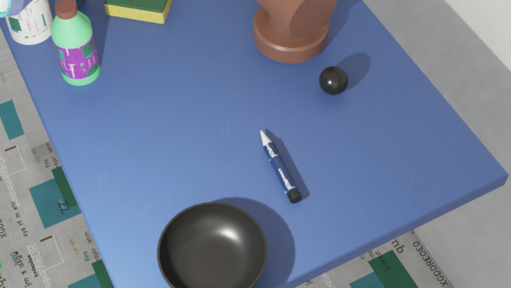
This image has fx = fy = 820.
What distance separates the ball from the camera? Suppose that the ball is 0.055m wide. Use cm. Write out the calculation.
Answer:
Actual size = 5.5 cm (given)
Edge pixels: (323, 70), (343, 90)
Apparent size = √((343 - 323)² + (90 - 70)²) = 28 px
Distance from the camera = focal length × actual size / apparent size = 820 × 5.5 / 28 = 161.1 cm
